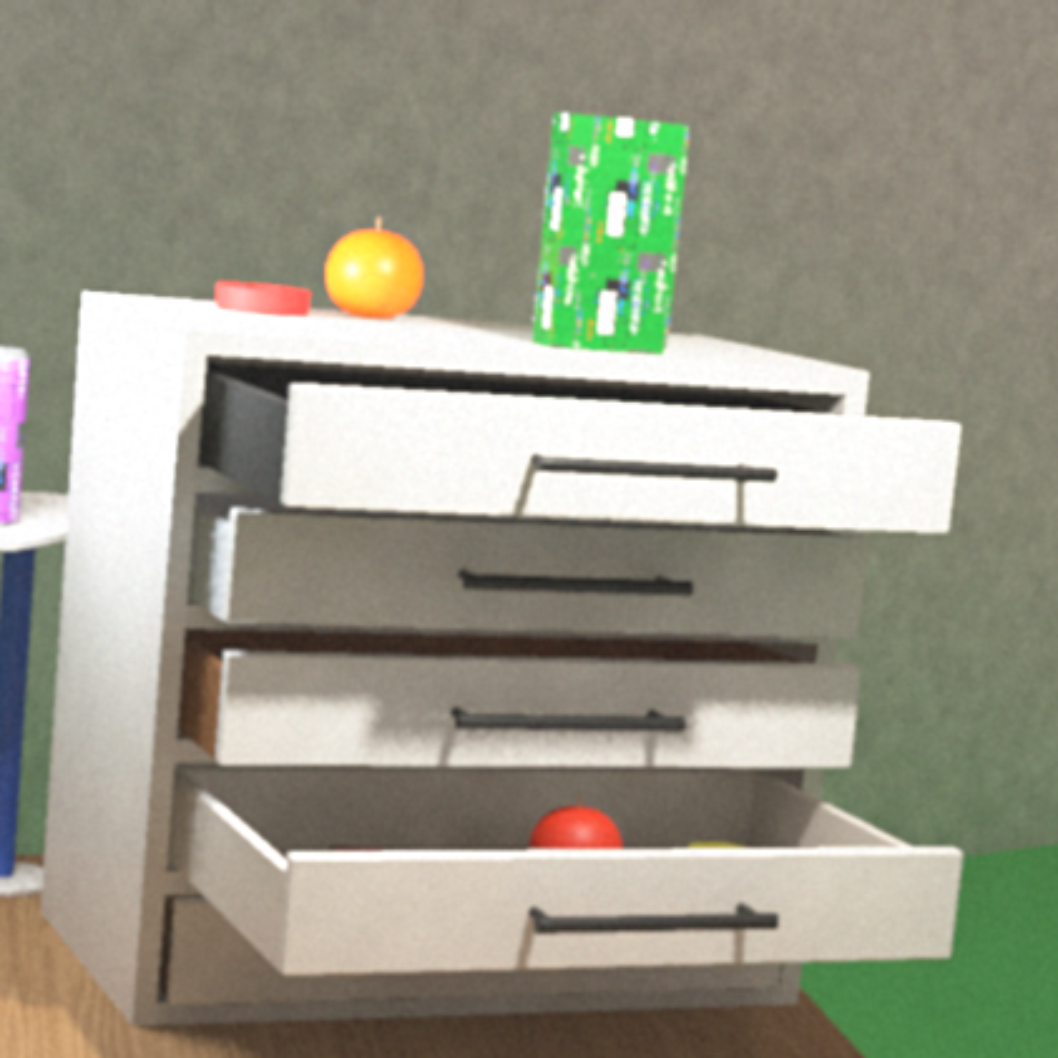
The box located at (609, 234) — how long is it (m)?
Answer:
0.16
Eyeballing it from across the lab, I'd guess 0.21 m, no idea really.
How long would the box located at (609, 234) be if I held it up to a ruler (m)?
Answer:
0.16
